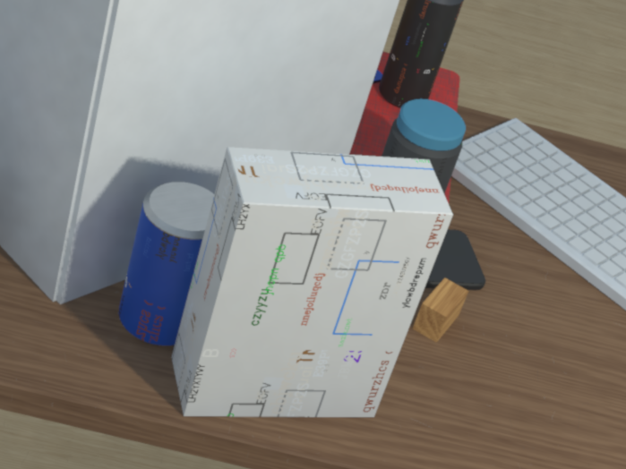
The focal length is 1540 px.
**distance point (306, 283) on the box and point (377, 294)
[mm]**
58 mm or so.

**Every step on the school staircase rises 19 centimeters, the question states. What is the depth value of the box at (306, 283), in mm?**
Depth: 1109 mm.

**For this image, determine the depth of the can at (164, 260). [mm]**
Its depth is about 1168 mm.

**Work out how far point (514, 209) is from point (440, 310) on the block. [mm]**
About 206 mm apart.

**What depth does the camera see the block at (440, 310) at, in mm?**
1300 mm, roughly.

